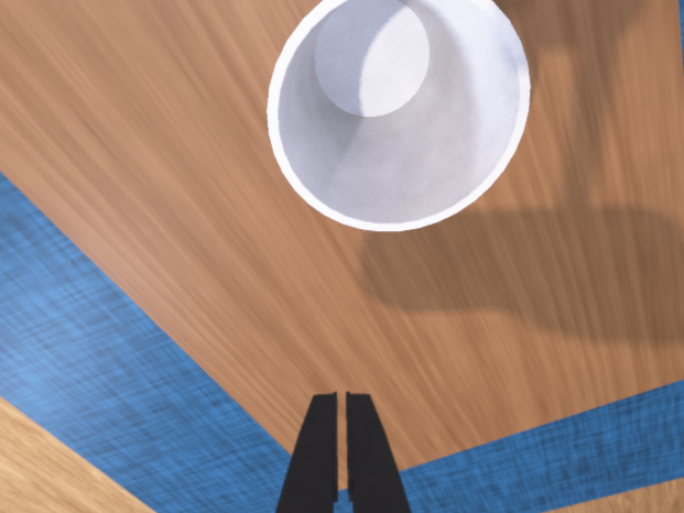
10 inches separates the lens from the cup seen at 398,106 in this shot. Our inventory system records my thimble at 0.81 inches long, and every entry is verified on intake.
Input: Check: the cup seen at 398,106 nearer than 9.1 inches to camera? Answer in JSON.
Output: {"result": false}
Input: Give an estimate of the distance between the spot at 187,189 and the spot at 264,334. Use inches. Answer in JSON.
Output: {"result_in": 4.8}
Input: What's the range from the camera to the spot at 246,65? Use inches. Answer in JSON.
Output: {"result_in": 9.5}
